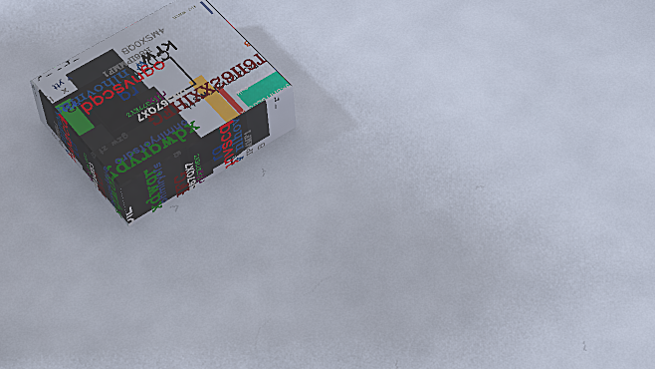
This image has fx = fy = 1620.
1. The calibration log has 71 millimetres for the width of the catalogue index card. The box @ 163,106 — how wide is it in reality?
Approx. 89 millimetres.
